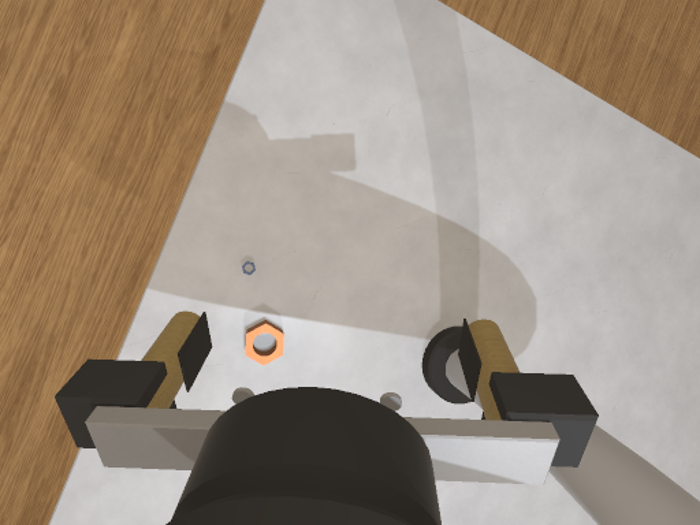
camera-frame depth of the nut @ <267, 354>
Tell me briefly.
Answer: Measured from the camera, the nut @ <267, 354> is 43 cm away.
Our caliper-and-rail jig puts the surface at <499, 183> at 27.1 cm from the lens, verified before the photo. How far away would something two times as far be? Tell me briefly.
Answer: Going by the figure you gave, it's 54.2 cm.
